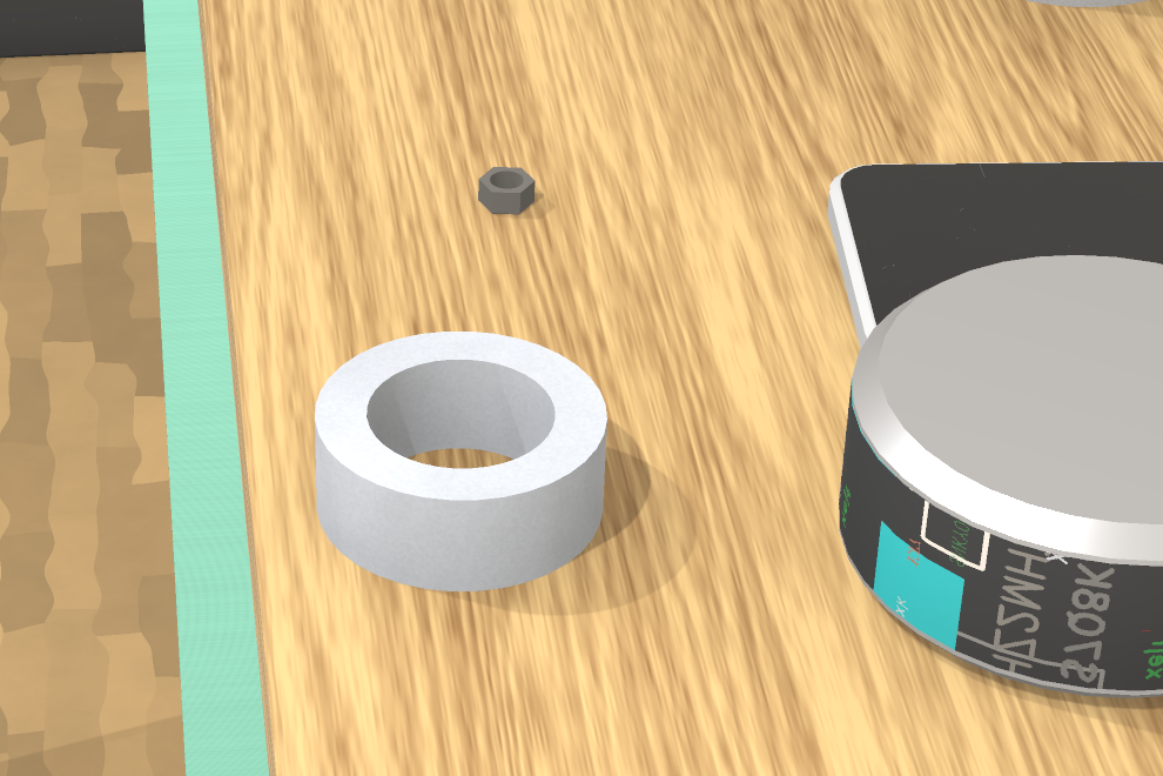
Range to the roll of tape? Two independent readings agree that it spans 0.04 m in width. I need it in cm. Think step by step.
Physical span = 4.0 cm, as given
Edge pixels: (316, 461), (604, 461)
Span in the image = 604 − 316 = 288 px
Focal length ≈ 3180 px
Distance from the camera = focal length × physical span ÷ span in the image = 3180 × 4.0 ÷ 288 = 44.2 cm
